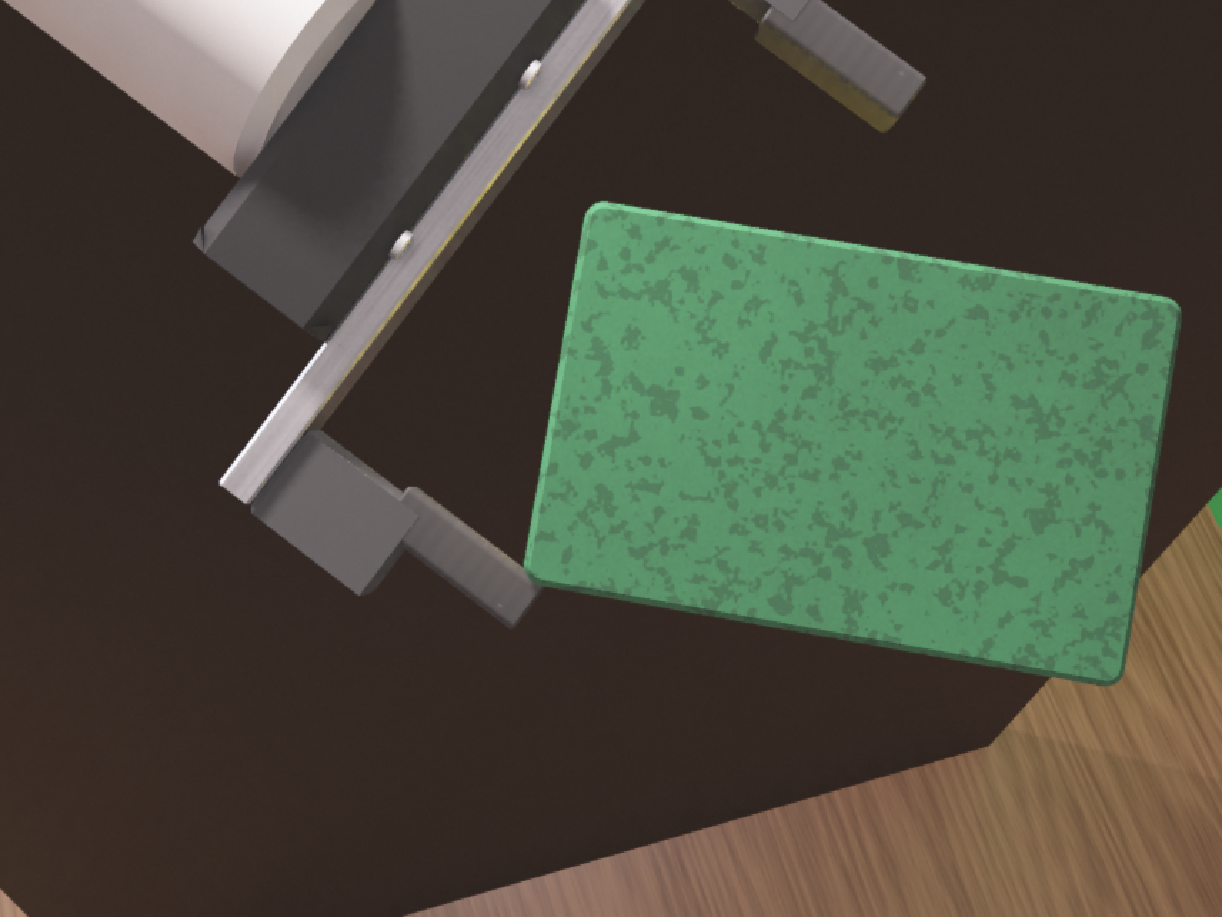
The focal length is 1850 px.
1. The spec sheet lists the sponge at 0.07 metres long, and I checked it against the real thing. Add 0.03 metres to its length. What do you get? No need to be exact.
It works out to 0.1 metres.
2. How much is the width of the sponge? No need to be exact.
0.05 metres
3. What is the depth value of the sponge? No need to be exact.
The camera is 0.22 metres from the sponge.
